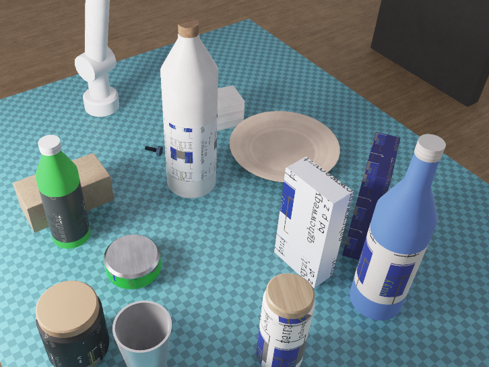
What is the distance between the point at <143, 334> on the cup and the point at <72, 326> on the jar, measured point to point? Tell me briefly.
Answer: roughly 4.3 inches
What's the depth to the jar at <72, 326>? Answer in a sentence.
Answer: The camera is 27 inches from the jar at <72, 326>.
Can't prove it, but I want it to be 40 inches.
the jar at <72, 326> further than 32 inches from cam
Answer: No.
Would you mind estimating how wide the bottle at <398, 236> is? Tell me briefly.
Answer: Around 2.9 inches across.
